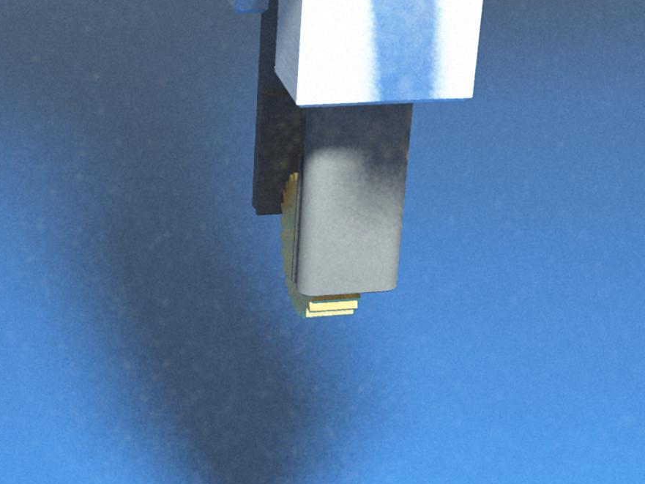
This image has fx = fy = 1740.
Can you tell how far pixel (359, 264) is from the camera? Roughly 328 millimeters
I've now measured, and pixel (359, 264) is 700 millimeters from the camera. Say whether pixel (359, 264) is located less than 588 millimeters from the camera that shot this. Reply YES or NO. NO
